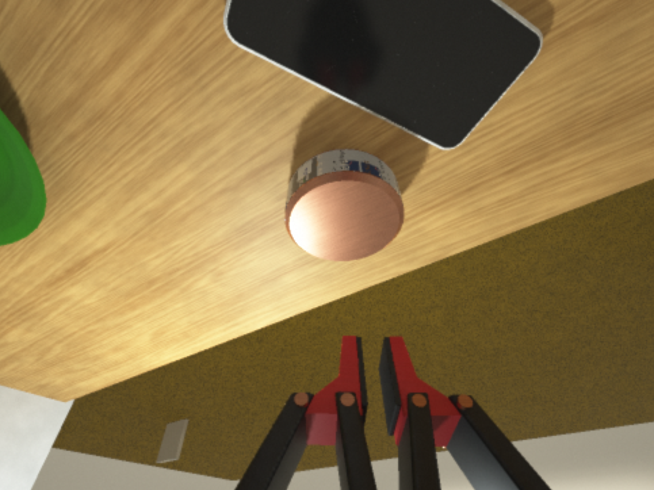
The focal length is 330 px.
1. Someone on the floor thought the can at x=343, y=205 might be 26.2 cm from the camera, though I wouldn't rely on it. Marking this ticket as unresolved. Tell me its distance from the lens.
22.1 cm
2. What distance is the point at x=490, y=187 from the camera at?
25.5 cm
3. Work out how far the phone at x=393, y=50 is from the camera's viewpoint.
17.9 cm
